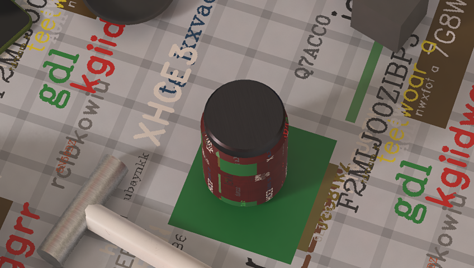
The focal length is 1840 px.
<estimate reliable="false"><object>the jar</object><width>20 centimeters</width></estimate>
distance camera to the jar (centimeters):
158
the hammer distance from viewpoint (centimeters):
164
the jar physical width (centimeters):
8
